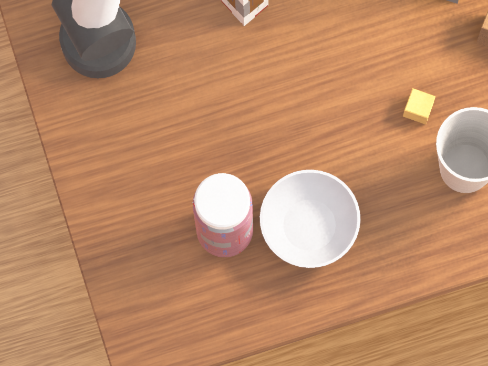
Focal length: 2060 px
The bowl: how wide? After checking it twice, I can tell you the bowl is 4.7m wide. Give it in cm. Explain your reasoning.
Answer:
4.7m can't be right, so I'll go by the picture.
Distance from the camera ≈ 222.8 cm
Edge pixels: (260, 218), (360, 218)
Apparent span = 360 − 260 = 100 px
True span = distance from the camera × apparent span / focal length = 222.8 × 100 / 2060 = 10.8 cm
